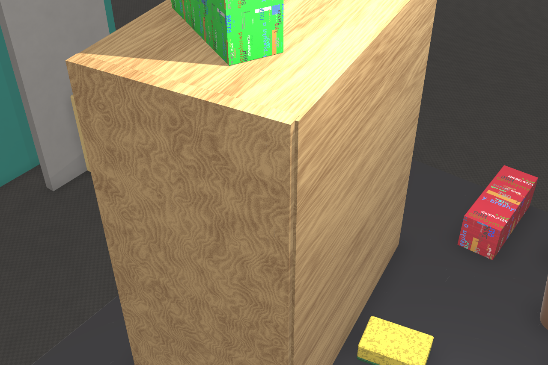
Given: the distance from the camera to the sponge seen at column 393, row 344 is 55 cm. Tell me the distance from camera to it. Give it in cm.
55
